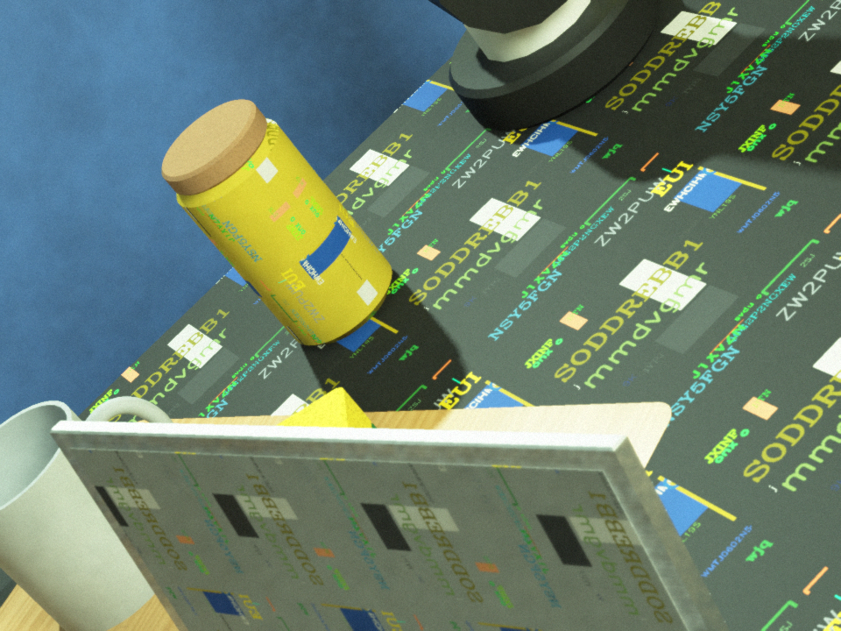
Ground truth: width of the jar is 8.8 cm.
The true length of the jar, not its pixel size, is 18.8 cm.
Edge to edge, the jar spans 8.8 cm.
